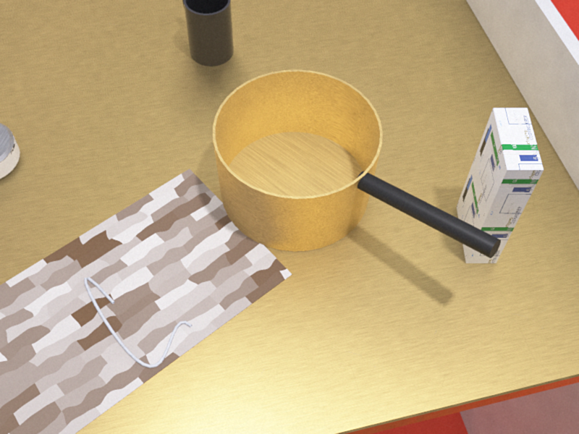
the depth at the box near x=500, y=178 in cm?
73.7 cm.
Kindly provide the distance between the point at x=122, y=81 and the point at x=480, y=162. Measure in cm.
53 cm.
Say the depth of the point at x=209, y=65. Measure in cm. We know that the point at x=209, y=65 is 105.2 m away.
I think there's been a mix-up: it looks like 105.2 cm, not 105.2 m.
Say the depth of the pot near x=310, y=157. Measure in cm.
95.2 cm.
